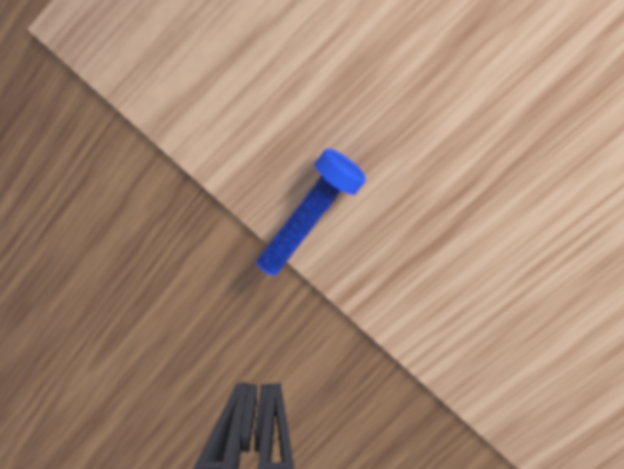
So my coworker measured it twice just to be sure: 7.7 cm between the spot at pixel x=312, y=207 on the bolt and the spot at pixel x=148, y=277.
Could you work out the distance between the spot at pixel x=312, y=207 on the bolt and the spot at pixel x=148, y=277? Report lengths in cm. 7.7 cm
